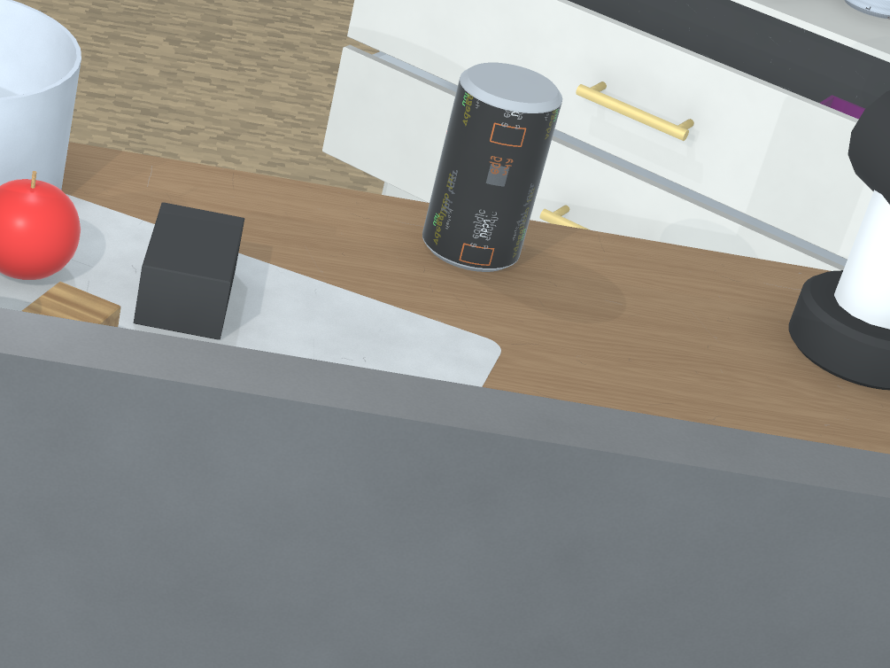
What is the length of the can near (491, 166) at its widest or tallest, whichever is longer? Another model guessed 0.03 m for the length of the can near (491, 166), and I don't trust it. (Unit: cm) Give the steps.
Distance ≈ 117.5 cm
Edges: (466, 269), (516, 65)
Apparent span = √((516 − 466)² + (269 − 65)²) = 210 px
Focal length ≈ 1830 px
Real span = distance × apparent span / focal length = 117.5 × 210 / 1830 = 13.5 cm
